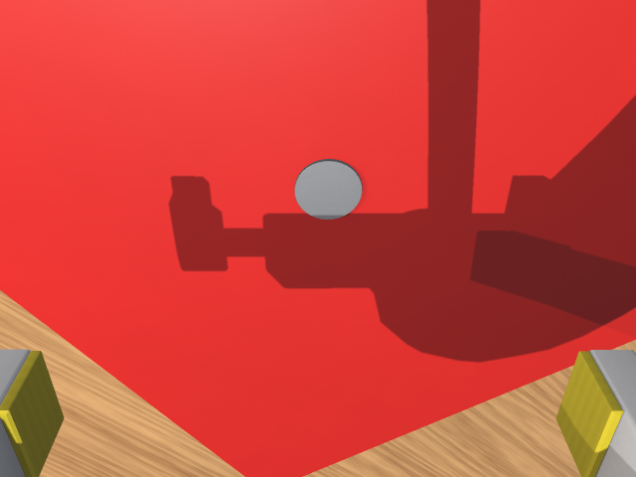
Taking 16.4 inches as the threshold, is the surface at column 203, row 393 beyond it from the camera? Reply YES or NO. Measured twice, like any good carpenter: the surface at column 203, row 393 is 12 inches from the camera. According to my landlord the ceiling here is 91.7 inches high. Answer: NO
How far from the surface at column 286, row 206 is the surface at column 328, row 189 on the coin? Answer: approximately 0.8 inches
